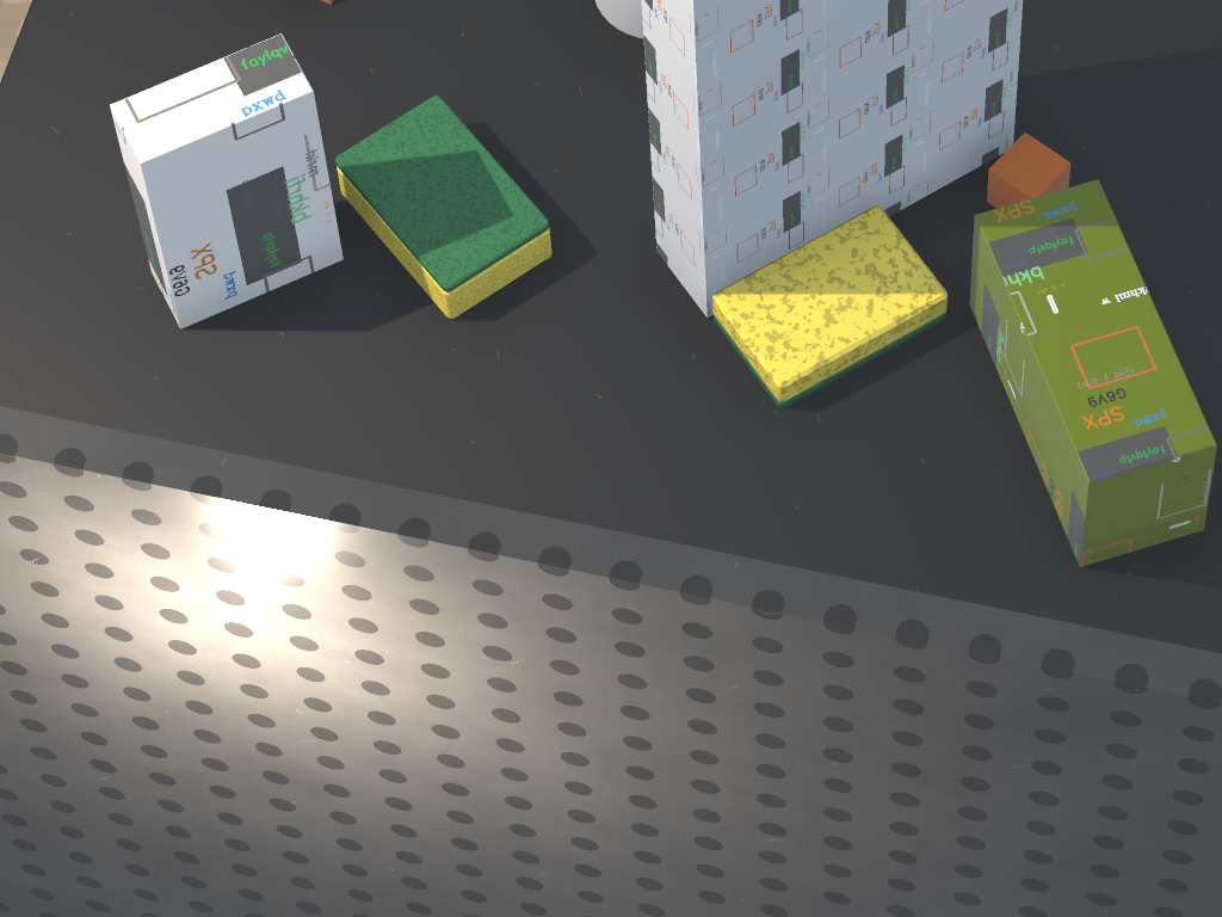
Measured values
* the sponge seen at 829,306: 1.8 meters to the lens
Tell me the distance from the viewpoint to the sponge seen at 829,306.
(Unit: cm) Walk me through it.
Distance from the camera = 180.0 cm (as stated)
There's nothing to calculate: the depth is 180.0 cm.
